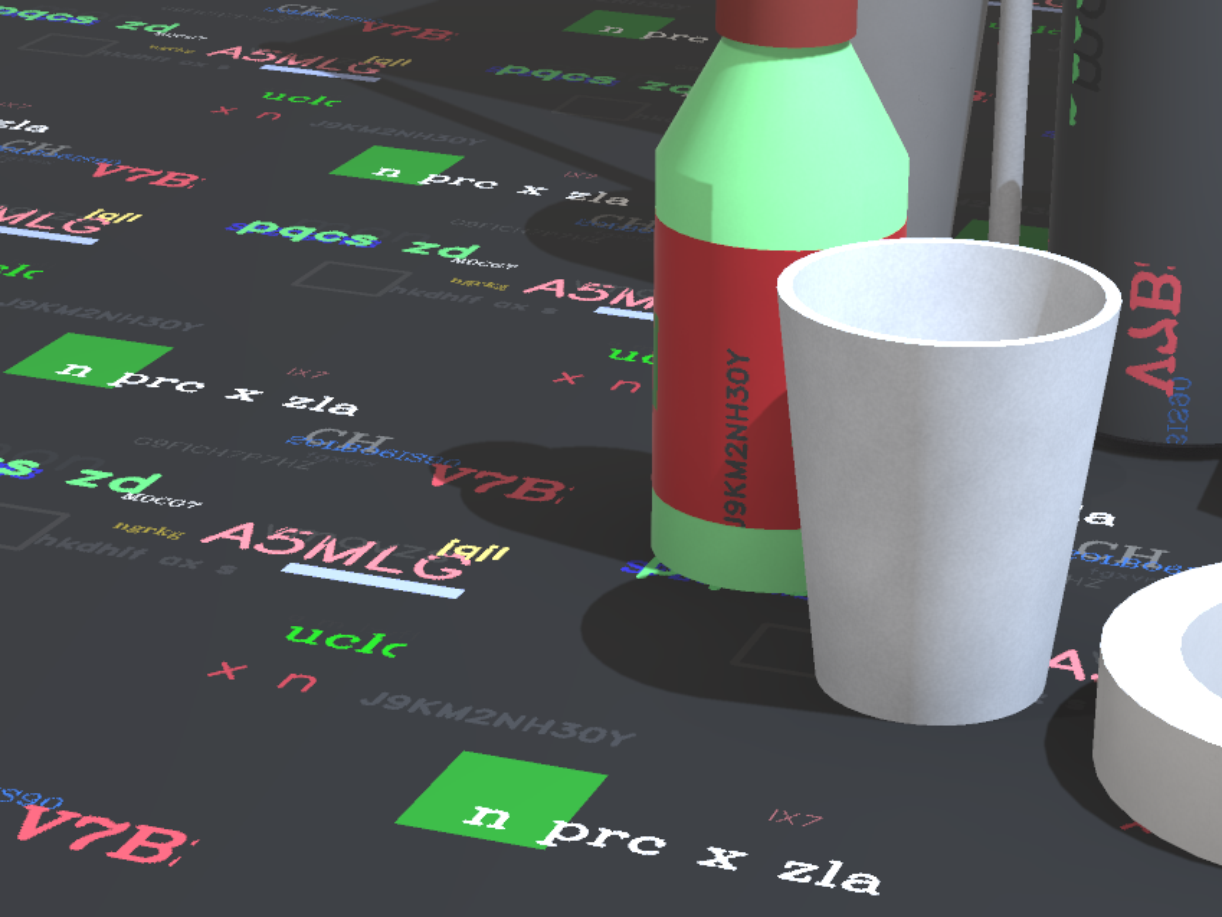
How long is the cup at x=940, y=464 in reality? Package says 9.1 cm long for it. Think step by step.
Real size = 9.1 cm, as given
There's nothing to calculate: the length is 9.1 cm.
